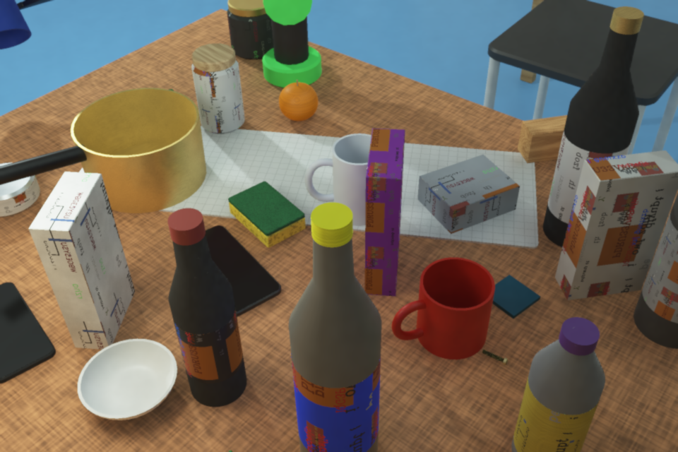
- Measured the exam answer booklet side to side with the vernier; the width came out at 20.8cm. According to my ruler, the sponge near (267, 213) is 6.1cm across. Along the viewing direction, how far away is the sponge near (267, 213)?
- 88.2cm
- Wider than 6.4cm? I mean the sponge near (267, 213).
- No
